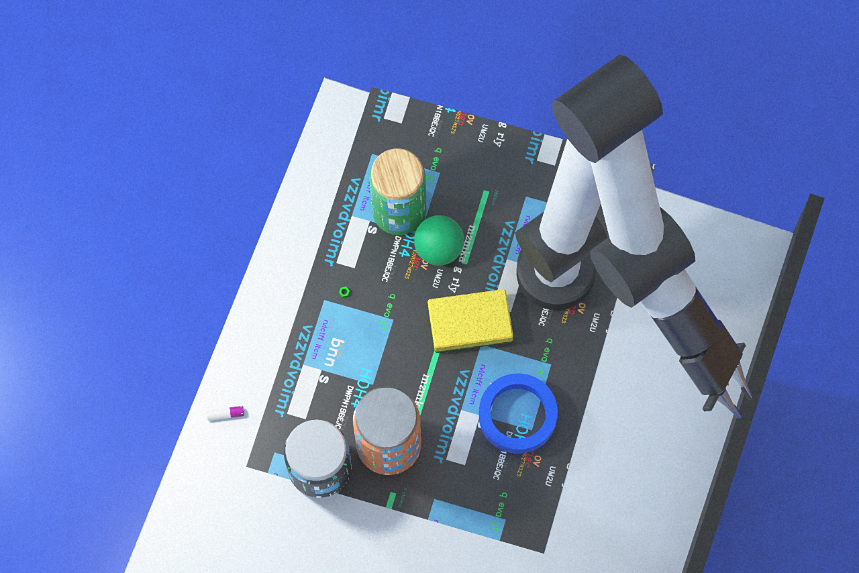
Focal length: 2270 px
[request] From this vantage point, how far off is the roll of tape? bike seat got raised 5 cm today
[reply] 307 cm.
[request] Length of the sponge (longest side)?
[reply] close to 11 cm
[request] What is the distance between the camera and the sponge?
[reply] Maybe 309 cm.
